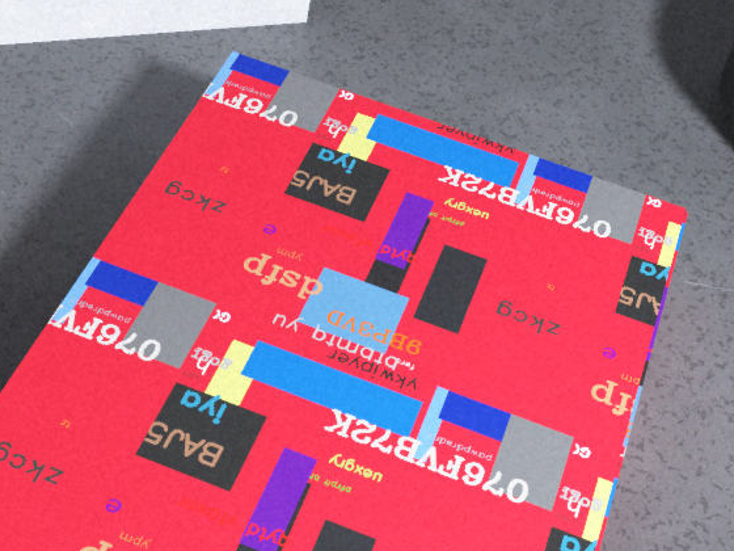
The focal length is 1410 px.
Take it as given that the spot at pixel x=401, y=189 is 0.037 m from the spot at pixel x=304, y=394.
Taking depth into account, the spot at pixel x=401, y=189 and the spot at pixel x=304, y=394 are 0.037 m apart.
